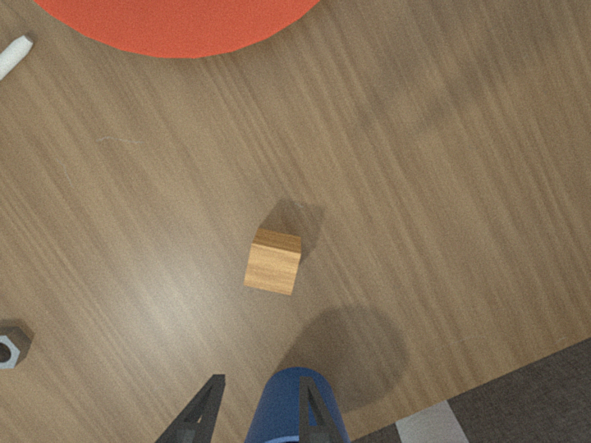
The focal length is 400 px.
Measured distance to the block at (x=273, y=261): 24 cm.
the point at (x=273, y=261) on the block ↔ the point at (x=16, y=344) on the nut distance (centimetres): 19.9
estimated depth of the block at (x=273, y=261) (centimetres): 24
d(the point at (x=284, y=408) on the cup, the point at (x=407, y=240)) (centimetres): 13.4
